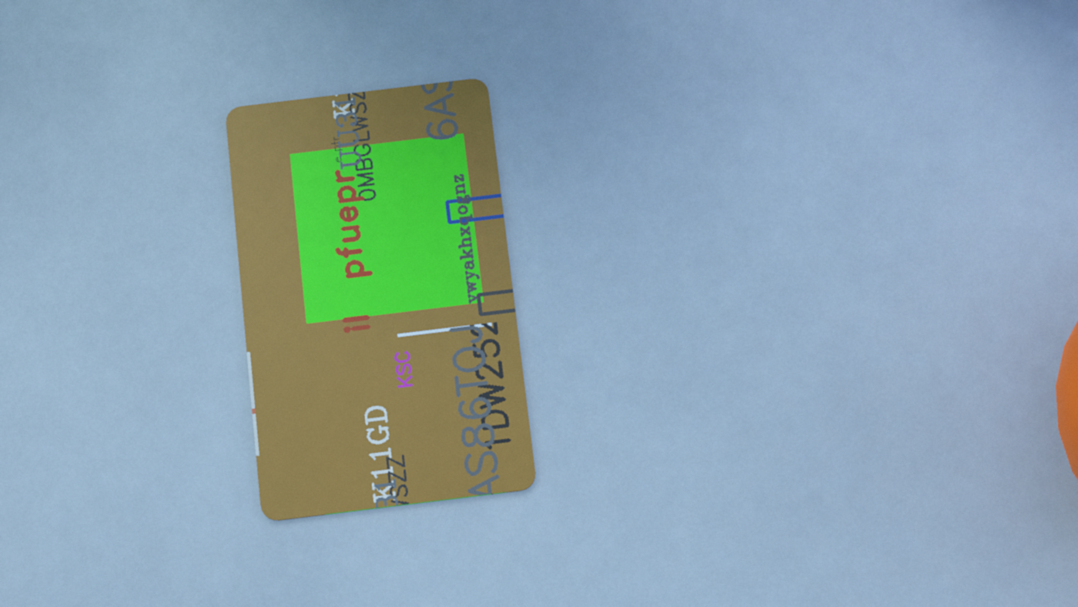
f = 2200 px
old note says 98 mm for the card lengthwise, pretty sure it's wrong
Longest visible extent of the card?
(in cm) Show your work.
Depth ≈ 44.0 cm
Endpoints: (350, 93), (400, 505)
Span in the image = √((400 - 350)² + (505 - 93)²) = 415 px
Physical span = depth × span in the image / focal length = 44.0 × 415 / 2200 = 8.3 cm
